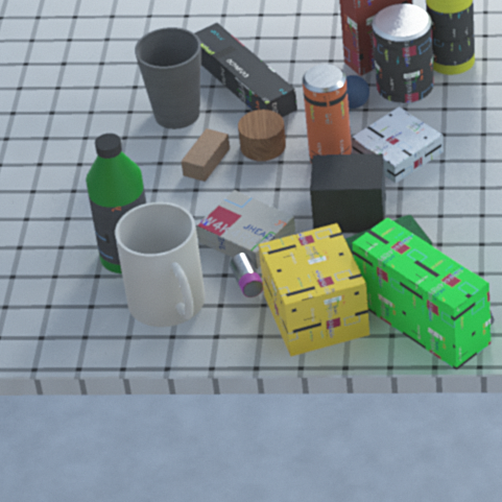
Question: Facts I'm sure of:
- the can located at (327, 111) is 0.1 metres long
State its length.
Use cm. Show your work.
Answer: Real size ≈ 10.0 cm (as stated)
There's nothing to calculate: the length is 10.0 cm.
